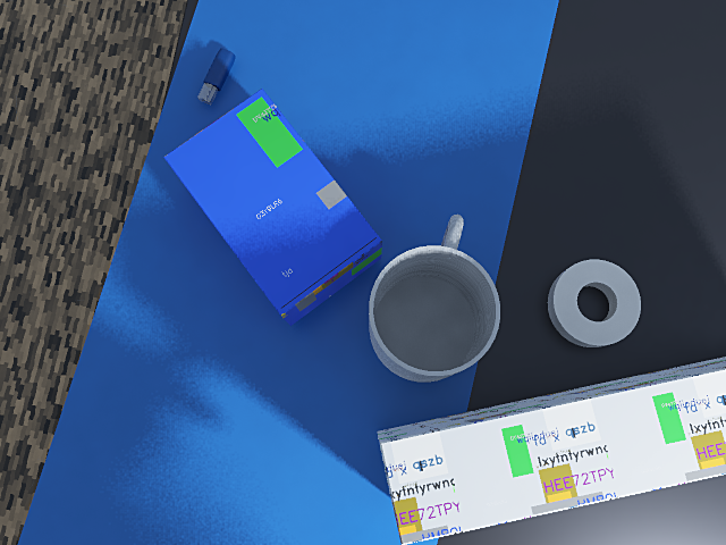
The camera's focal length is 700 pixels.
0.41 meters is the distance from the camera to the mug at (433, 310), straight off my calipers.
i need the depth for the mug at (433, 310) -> 0.41 meters
